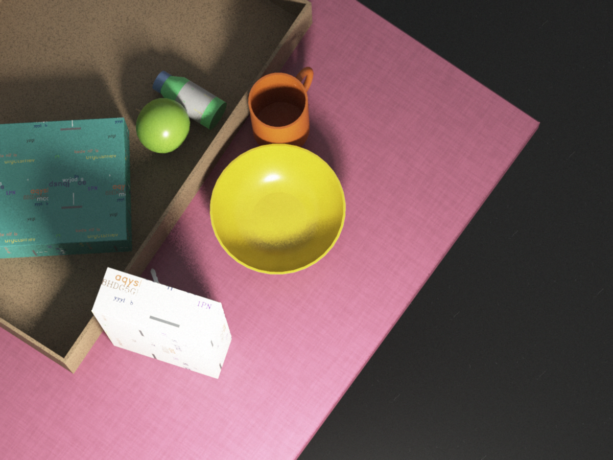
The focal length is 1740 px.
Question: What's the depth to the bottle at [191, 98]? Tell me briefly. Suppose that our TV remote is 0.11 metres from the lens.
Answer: Roughly 2.41 metres from the viewpoint.

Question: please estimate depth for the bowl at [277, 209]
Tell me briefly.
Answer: Roughly 2.41 metres from the viewpoint.

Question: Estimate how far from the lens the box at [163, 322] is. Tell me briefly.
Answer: The depth is 2.15 metres.

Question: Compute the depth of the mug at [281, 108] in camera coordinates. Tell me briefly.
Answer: It's about 2.45 metres away.

